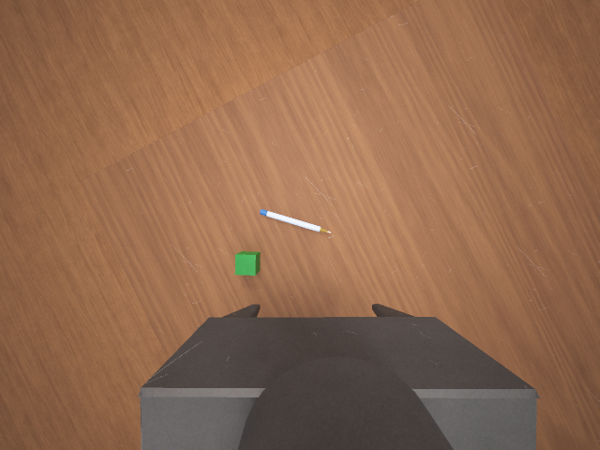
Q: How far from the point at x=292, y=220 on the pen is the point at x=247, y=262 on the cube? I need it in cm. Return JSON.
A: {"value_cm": 9}
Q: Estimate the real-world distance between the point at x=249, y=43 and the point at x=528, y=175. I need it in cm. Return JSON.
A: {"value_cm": 119.3}
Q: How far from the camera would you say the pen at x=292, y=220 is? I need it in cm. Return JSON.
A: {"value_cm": 32.2}
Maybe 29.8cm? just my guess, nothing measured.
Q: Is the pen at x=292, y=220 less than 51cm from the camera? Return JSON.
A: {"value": true}
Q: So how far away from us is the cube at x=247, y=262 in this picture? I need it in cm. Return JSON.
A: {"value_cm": 30.5}
